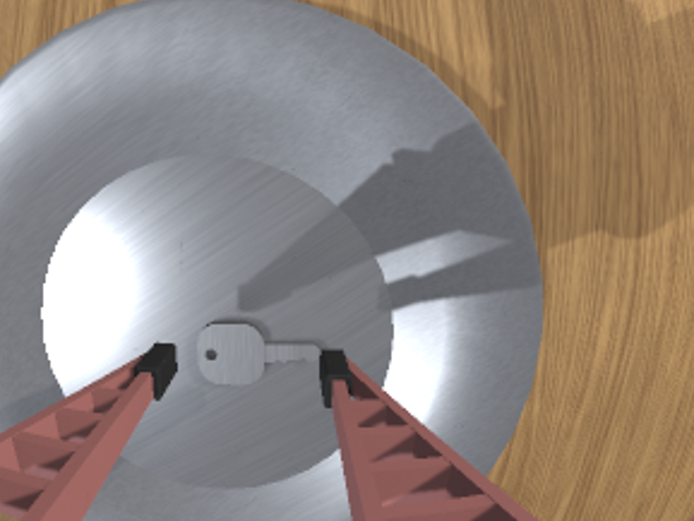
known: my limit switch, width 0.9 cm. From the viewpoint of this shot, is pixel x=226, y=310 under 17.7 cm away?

yes

